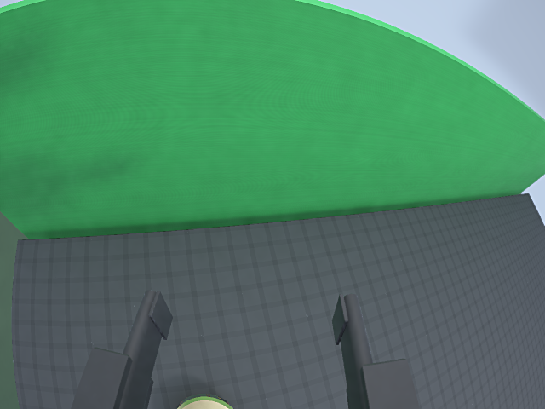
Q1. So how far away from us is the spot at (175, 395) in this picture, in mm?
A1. Around 273mm

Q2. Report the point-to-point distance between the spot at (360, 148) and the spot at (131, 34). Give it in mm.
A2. Around 310mm

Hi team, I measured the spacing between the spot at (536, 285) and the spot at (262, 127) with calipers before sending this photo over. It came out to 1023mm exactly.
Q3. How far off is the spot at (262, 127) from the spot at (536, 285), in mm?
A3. 1023mm

